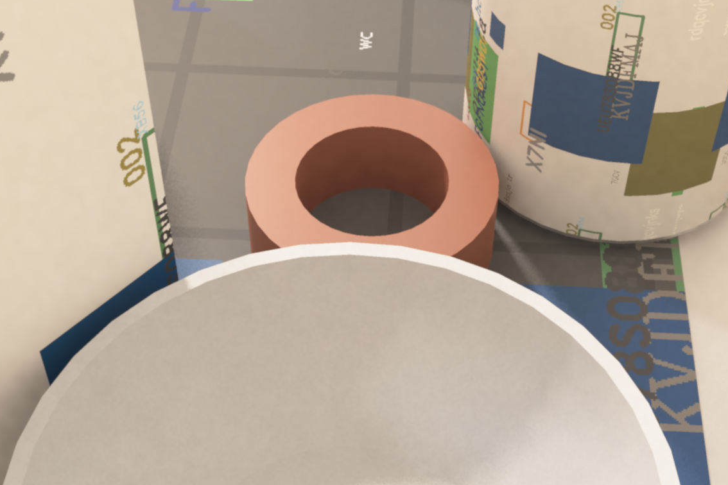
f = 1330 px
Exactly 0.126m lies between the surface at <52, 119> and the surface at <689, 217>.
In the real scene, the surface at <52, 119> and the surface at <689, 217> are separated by 0.126m, point to point.
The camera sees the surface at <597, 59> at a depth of 0.22m.
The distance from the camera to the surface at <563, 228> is 0.252m.
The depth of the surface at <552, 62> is 0.226m.
